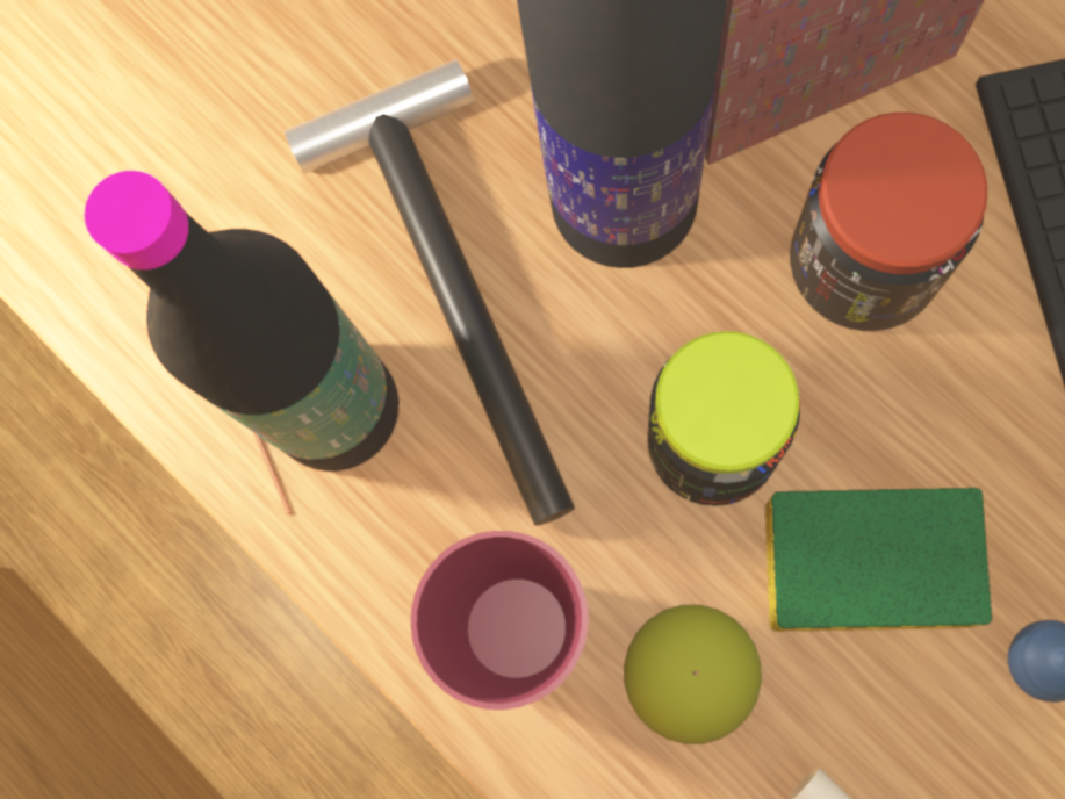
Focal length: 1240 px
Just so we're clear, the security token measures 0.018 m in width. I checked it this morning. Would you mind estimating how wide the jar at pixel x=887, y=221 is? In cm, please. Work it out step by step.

Distance ≈ 62.7 cm
Endpoints: (817, 167), (952, 272)
Size in the image = √((952 - 817)² + (272 - 167)²) = 171 px
Real size = distance · size in the image / focal length = 62.7 · 171 / 1240 = 8.6 cm
